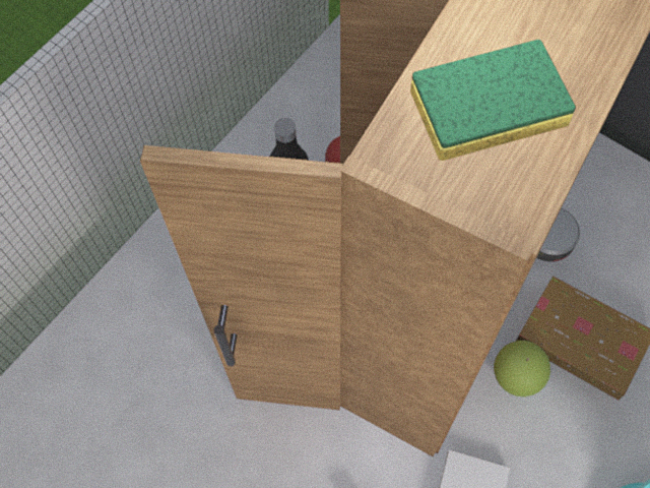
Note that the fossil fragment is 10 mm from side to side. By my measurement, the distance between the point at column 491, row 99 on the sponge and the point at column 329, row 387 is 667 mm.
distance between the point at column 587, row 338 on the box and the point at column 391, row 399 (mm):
389
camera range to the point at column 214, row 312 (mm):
1035
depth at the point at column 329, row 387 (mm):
1272
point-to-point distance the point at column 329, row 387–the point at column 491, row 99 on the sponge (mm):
667
